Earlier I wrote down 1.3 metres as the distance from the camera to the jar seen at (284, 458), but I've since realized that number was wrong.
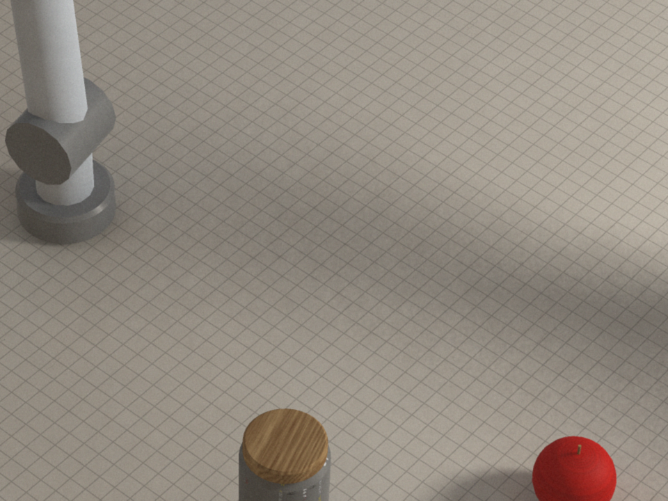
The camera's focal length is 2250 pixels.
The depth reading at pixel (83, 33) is 2.3 metres.
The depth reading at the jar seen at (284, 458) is 1.7 metres.
